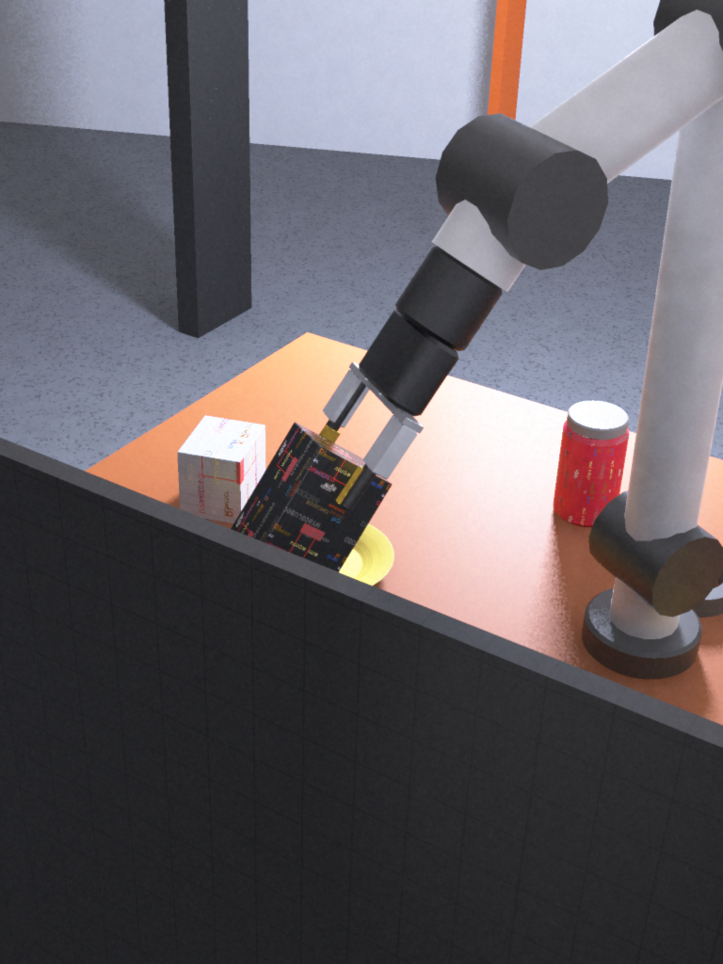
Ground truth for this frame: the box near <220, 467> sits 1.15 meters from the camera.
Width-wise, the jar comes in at 0.06 meters.
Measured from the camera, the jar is 1.15 meters away.
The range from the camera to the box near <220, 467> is 1.15 meters.
